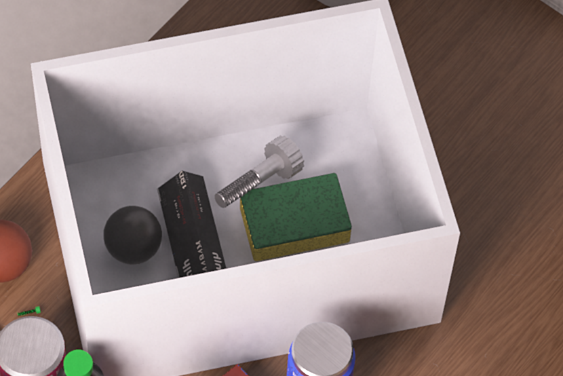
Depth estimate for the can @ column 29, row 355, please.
The z-distance from the camera to the can @ column 29, row 355 is 241 cm.
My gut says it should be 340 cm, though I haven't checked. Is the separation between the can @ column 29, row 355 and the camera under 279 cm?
yep
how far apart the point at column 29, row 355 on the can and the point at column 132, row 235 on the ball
A straight line from the point at column 29, row 355 on the can to the point at column 132, row 235 on the ball would be 20 cm long.
